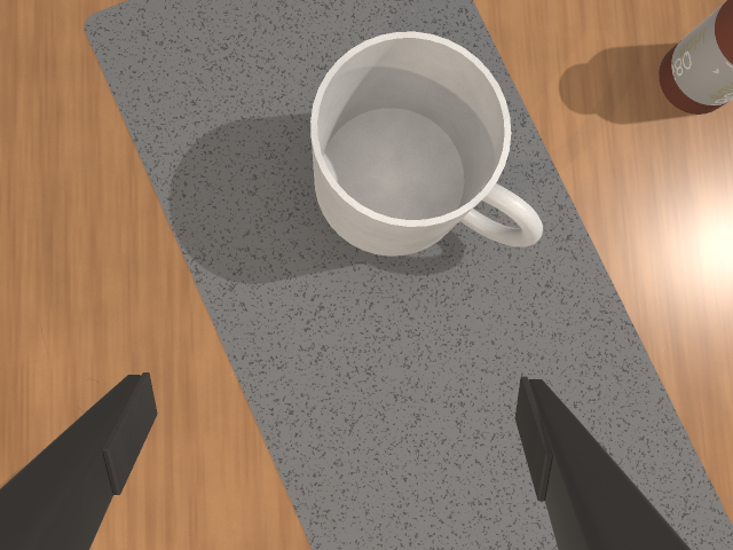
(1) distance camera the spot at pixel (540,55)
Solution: 39.4 cm
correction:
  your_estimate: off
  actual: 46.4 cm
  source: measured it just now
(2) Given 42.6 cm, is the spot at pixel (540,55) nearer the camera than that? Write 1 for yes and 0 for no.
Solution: 0
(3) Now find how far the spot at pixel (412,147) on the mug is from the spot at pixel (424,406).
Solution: 17.6 cm
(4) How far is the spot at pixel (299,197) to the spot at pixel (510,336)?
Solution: 17.2 cm
